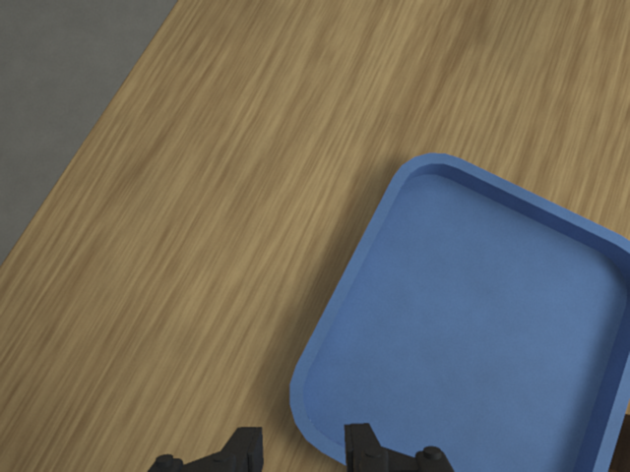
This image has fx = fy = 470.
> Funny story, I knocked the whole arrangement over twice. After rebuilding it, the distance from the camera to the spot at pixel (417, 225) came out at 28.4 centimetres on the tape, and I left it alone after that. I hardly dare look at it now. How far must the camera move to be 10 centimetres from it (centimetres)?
18.4 centimetres
